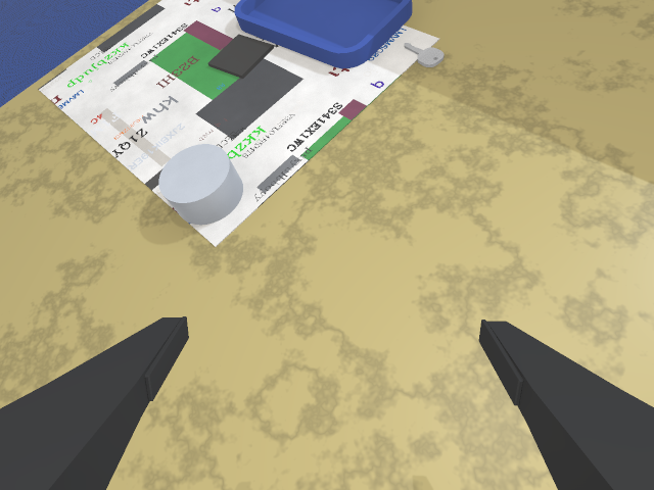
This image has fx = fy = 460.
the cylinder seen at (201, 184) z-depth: 37 cm
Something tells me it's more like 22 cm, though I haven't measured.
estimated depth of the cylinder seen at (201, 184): 37 cm
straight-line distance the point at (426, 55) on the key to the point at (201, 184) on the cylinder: 25 cm
